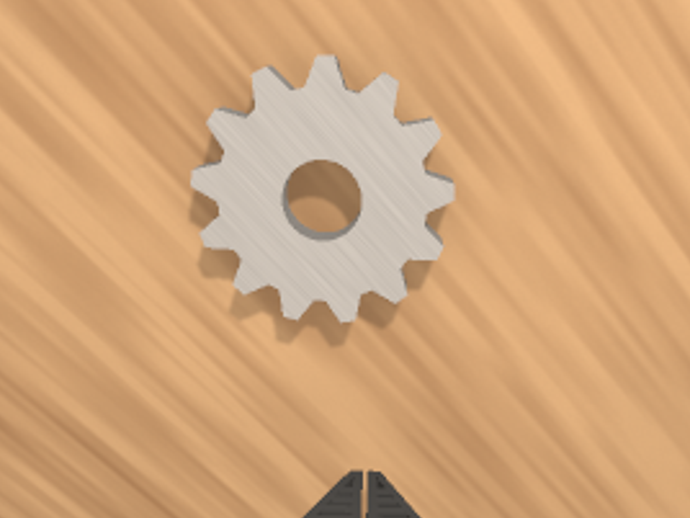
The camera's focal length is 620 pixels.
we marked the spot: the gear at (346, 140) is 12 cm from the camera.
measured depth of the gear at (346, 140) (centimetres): 12
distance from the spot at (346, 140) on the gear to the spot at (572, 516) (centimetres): 10.7
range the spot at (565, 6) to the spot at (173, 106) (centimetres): 7.4
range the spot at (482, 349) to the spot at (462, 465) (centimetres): 3.1
